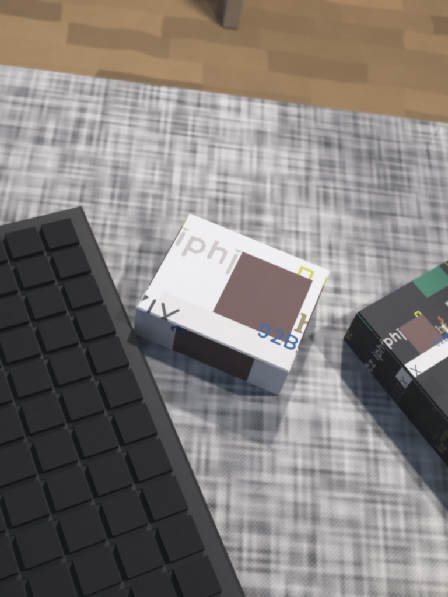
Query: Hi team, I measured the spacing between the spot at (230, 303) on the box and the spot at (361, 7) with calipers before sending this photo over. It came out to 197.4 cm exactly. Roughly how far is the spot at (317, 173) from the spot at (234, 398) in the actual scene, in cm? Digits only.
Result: 21.6
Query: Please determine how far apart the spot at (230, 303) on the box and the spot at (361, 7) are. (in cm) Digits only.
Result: 197.4
